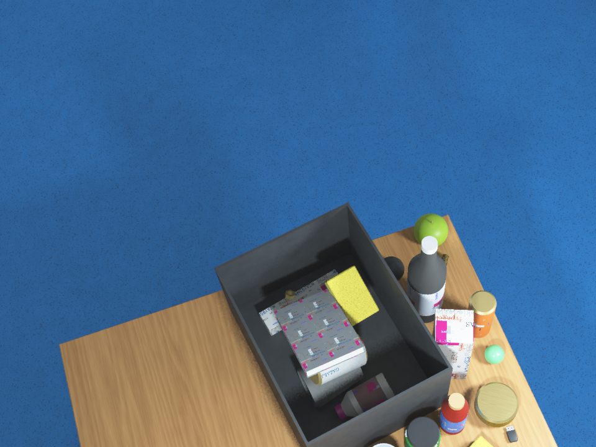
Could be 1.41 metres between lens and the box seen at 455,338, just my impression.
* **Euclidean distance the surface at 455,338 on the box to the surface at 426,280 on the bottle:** 0.13 metres.
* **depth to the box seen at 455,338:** 1.71 metres.
